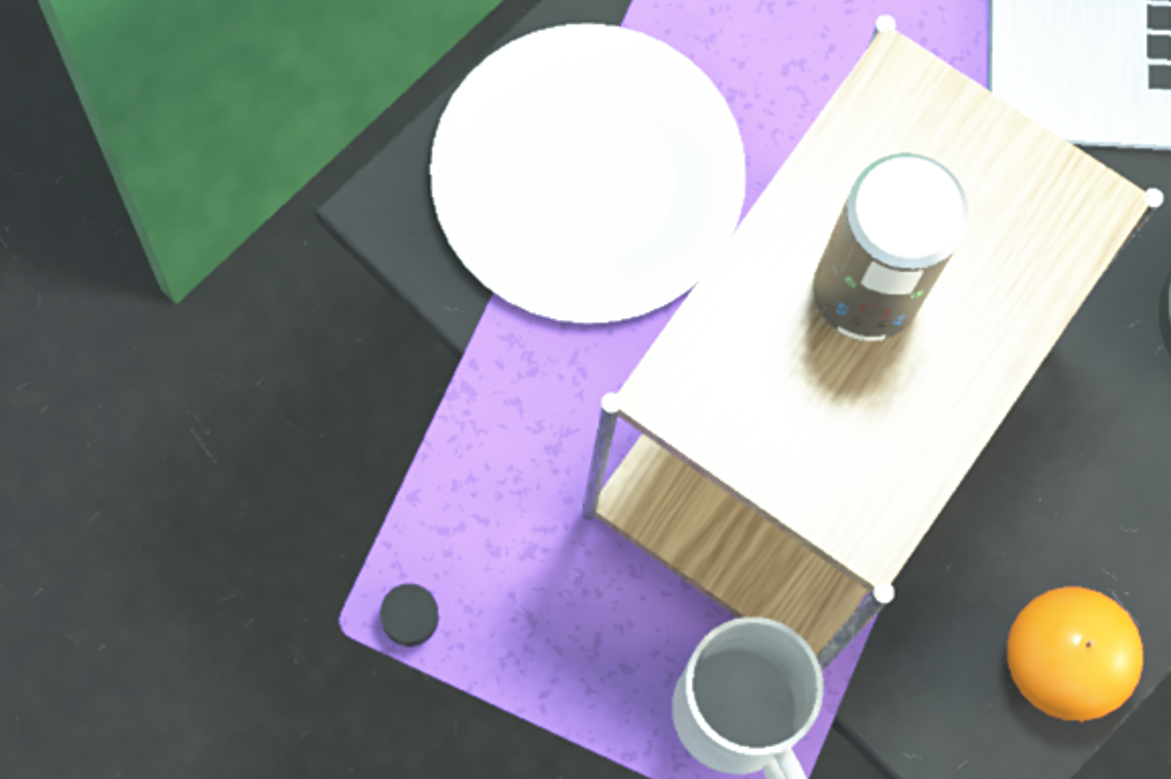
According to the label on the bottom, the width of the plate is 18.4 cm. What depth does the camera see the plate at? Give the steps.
Physical span = 18.4 cm (as stated)
Edge pixels: (433, 173), (743, 173)
Span in pixels = 743 - 433 = 310 px
Focal length ~ 2680 px
Depth = focal length * physical span / span in pixels = 2680 * 18.4 / 310 = 159.1 cm
